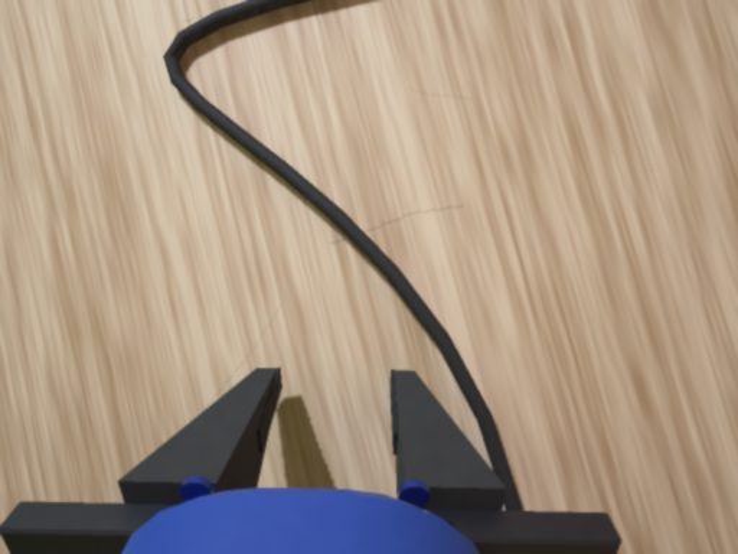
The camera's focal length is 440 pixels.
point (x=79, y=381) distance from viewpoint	14.3 cm.
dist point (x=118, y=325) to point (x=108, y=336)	0.5 cm.
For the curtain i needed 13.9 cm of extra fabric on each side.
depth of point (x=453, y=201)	12.7 cm.
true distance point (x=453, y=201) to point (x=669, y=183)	5.7 cm.
